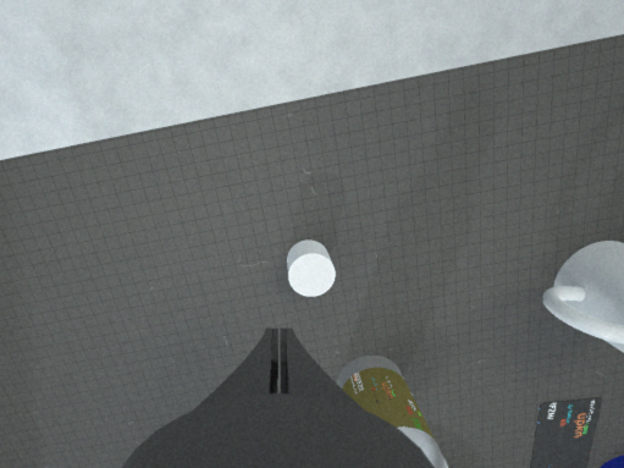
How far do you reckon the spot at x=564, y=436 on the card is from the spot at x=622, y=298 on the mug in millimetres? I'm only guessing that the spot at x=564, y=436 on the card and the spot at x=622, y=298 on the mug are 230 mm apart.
about 177 mm
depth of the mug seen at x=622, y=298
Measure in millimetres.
about 232 mm
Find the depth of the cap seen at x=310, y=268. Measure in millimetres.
about 227 mm
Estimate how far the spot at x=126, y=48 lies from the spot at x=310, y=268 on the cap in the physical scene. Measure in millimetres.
about 914 mm
